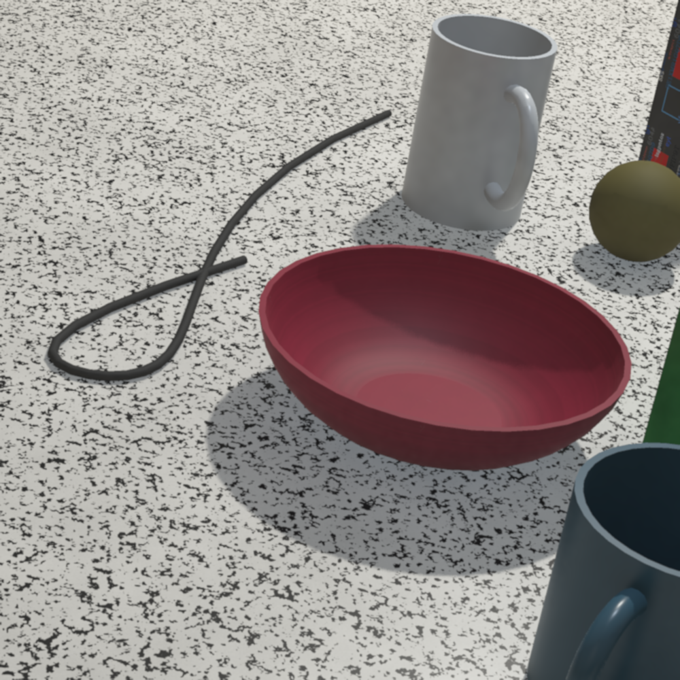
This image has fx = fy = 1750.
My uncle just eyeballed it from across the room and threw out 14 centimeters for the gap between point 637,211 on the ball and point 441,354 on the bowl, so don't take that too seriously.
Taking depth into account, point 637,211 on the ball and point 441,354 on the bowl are 17.5 centimeters apart.
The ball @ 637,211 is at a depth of 95.1 centimeters.
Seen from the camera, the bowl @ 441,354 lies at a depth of 84.1 centimeters.
